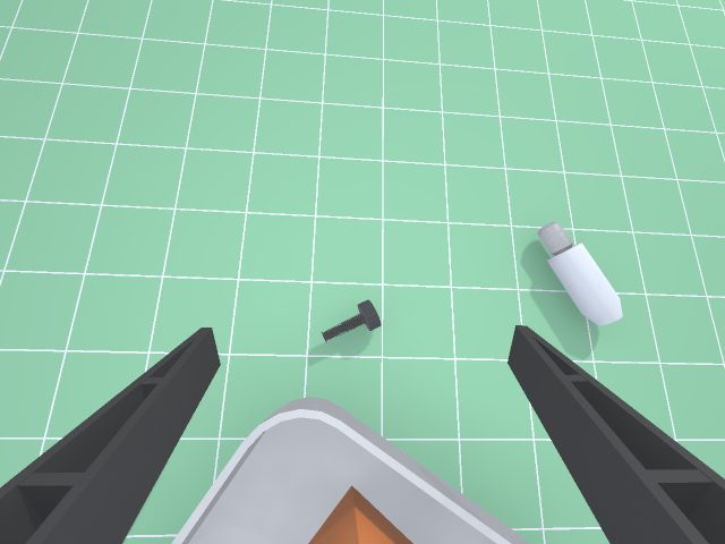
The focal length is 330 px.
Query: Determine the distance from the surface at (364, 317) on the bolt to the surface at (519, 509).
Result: Approximately 9.5 cm
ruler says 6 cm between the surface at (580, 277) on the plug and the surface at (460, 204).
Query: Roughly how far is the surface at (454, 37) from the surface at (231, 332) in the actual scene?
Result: Approximately 19.6 cm
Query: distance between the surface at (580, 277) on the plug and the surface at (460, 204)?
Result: 6 cm
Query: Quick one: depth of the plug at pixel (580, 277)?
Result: Approximately 13.9 cm
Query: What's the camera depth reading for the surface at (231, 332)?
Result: Approximately 13.5 cm
